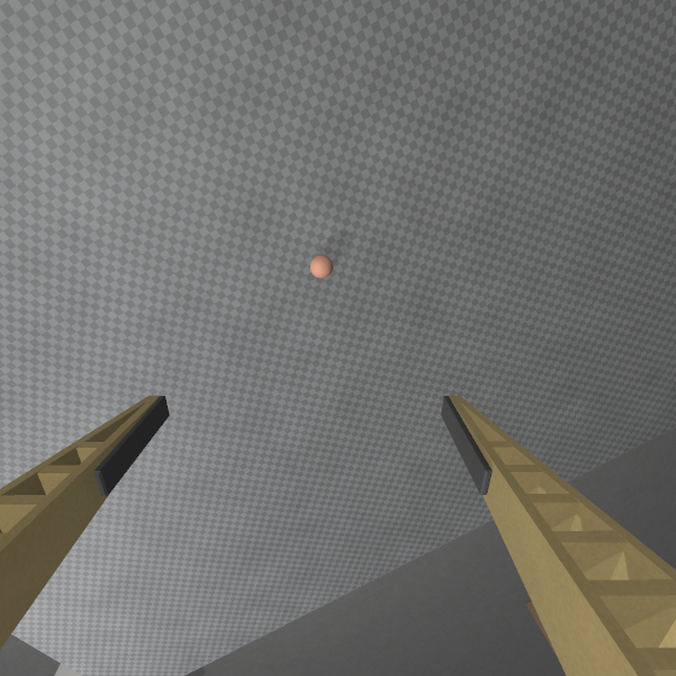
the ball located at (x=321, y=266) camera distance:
0.364 m
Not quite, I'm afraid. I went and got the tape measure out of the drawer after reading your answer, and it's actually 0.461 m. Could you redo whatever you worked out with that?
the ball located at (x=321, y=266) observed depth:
0.461 m
